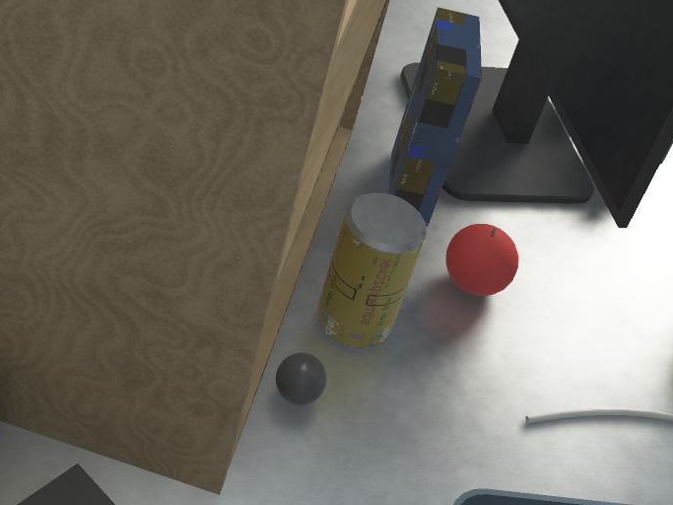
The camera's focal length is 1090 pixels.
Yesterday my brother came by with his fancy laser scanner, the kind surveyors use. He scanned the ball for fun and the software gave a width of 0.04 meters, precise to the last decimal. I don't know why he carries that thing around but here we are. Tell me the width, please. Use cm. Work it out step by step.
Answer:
Real size ≈ 4.0 cm (from the question)
There's nothing to calculate: the width is 4.0 cm.
